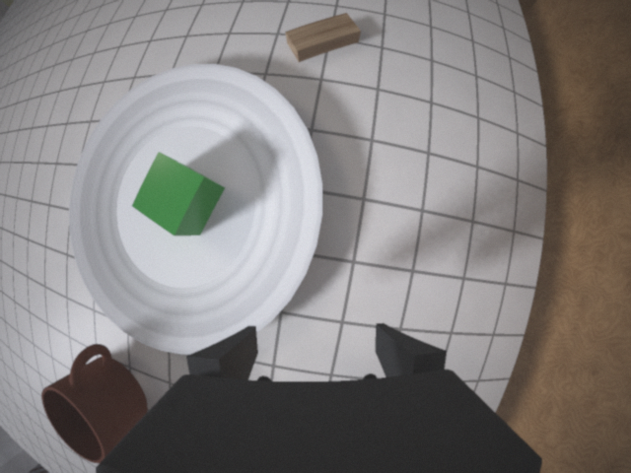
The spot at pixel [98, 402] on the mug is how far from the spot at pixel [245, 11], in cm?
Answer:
37.7 cm
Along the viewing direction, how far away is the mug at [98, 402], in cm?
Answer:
14.8 cm
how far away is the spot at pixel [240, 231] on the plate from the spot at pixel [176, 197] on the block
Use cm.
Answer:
5.6 cm
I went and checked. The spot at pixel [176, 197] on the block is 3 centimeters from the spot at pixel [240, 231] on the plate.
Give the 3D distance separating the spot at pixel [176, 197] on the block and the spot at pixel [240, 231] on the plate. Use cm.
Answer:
3 cm
